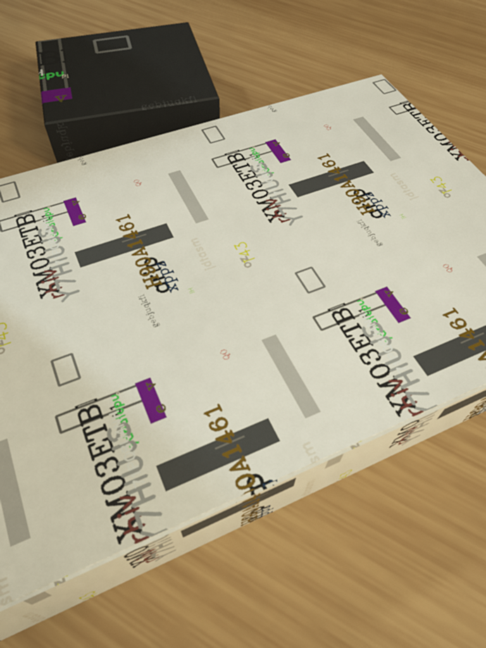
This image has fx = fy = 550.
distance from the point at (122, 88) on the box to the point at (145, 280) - 126 mm
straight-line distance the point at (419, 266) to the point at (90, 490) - 138 mm
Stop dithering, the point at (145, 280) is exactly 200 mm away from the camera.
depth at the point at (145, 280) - 200 mm
